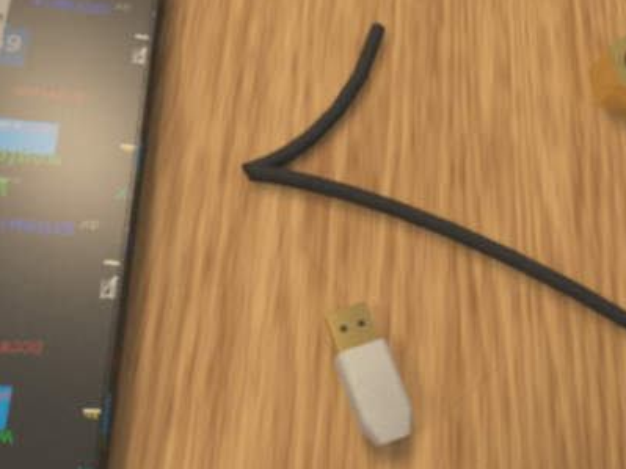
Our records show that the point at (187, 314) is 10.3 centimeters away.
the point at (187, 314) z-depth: 10.3 centimeters
